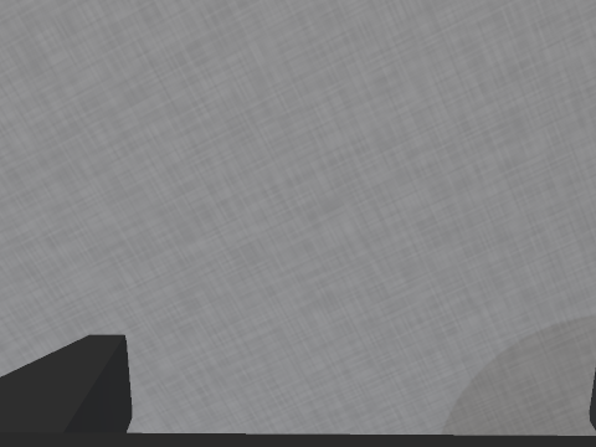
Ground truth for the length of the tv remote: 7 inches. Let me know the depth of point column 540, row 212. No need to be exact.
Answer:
10 inches
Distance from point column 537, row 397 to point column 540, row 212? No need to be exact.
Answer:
3 inches
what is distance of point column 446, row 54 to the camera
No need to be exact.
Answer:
9 inches
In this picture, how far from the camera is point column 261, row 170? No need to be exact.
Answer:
10 inches
